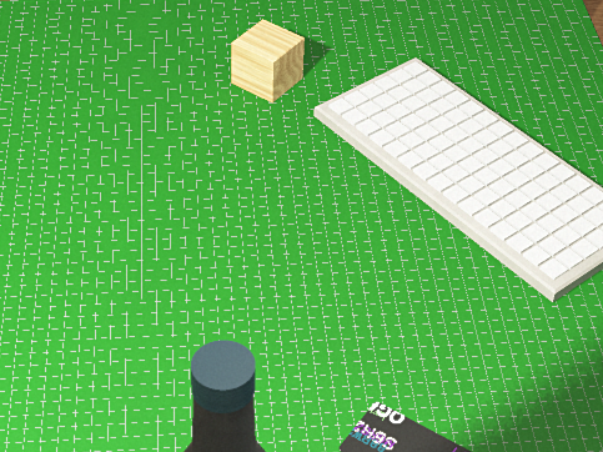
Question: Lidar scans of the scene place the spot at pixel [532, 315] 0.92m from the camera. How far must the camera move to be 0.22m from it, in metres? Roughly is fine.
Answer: 0.7m

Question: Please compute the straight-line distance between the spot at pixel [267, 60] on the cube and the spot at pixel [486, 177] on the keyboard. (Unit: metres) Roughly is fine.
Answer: 0.2m

